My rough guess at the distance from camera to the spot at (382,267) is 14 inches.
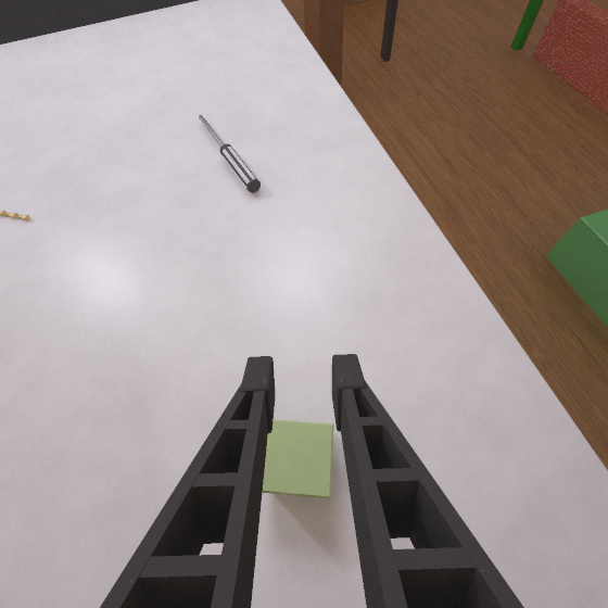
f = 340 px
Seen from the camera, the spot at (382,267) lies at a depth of 12 inches.
